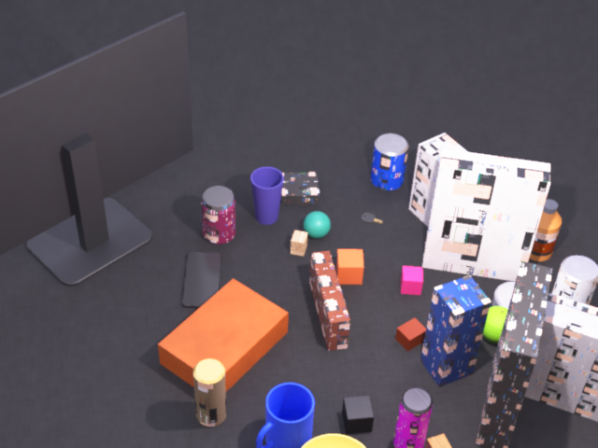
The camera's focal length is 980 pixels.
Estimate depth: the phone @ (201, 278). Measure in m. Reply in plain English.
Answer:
The camera sees the phone @ (201, 278) at a depth of 1.98 meters.
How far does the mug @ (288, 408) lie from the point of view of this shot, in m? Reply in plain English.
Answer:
Relative to the camera, the mug @ (288, 408) sits at a depth of 1.73 meters.
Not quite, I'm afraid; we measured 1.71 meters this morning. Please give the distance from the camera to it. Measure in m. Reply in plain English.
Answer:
Measured from the camera, the mug @ (288, 408) is 1.71 meters away.
